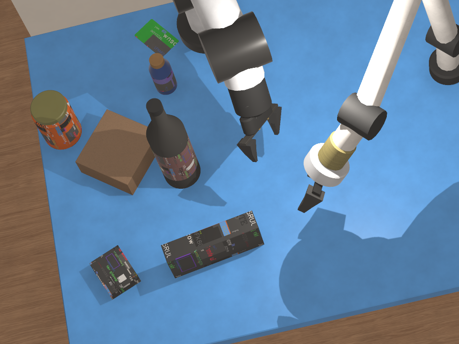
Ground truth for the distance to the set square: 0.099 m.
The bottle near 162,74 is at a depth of 3 m.
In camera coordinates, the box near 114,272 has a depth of 2.89 m.
